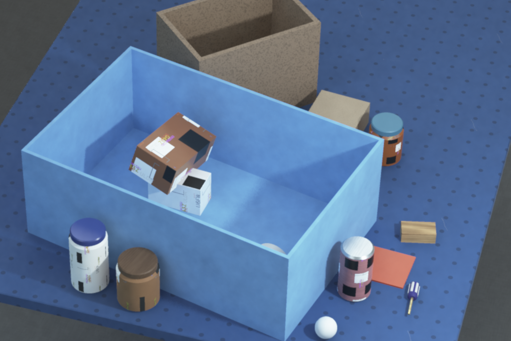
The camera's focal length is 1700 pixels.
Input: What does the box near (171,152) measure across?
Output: 0.4 feet
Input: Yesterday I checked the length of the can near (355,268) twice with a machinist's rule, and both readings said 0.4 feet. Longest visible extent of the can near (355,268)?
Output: 0.4 feet
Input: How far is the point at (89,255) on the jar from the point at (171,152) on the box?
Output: 1 foot
